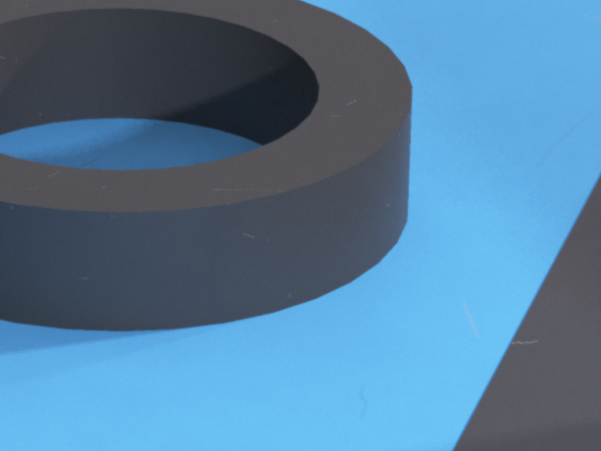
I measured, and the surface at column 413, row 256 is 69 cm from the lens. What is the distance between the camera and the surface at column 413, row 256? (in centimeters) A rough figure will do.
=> 69 cm
